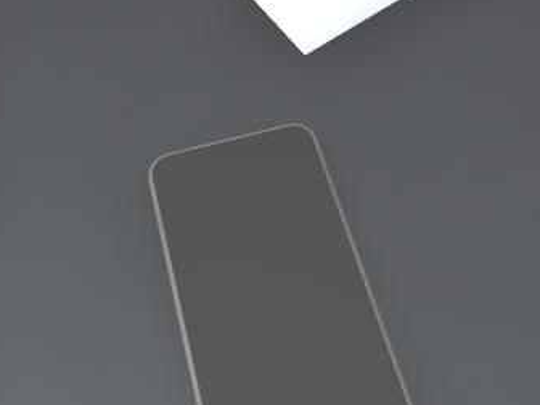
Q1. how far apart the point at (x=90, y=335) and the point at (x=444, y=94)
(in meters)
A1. I get 0.189 m.

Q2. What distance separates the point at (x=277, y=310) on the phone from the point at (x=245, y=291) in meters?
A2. I'd say 0.015 m.

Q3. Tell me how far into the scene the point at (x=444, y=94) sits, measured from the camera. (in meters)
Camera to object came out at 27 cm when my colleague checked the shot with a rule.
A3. 0.27 m.

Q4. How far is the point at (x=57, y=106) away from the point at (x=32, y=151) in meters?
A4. I get 0.024 m.

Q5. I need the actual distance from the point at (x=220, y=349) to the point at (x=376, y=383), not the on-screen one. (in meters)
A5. I get 0.058 m.

